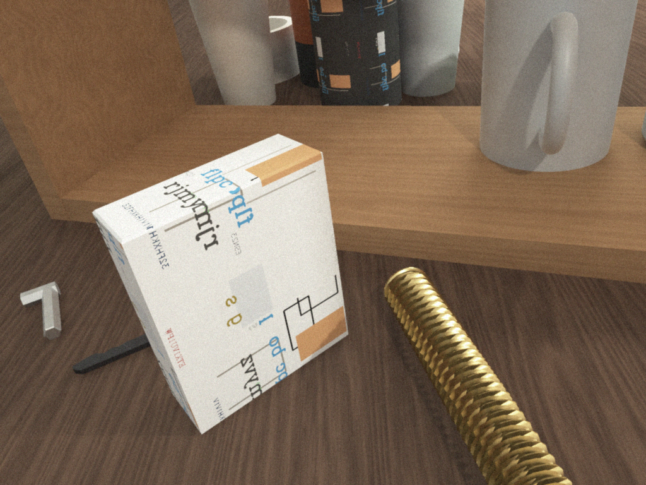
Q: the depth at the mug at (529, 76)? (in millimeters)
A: 252 mm
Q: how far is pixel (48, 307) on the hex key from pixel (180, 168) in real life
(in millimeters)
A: 125 mm
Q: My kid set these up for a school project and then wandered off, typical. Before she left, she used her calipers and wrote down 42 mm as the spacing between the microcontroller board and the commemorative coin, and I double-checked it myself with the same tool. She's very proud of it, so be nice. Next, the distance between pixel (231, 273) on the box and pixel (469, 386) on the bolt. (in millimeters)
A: 82 mm
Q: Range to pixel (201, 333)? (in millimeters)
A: 168 mm
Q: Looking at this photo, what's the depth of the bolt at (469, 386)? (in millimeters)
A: 160 mm
